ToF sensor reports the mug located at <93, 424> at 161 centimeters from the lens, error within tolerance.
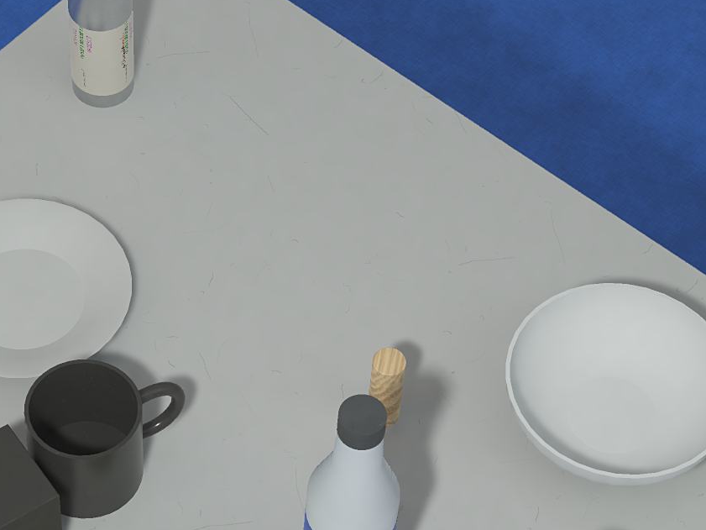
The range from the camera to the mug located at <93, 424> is 161 centimeters.
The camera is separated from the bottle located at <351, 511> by 143 centimeters.
